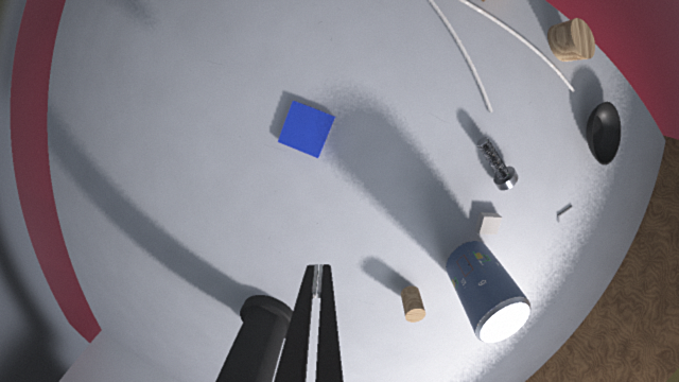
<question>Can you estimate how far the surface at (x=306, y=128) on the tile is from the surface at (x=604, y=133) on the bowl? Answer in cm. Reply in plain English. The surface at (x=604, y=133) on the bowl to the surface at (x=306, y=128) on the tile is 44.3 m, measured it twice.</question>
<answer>Roughly 44.3 cm. The 44.3 m figure must have the wrong number or unit.</answer>
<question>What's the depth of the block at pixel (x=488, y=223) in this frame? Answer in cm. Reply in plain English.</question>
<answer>The depth is 26.7 cm.</answer>
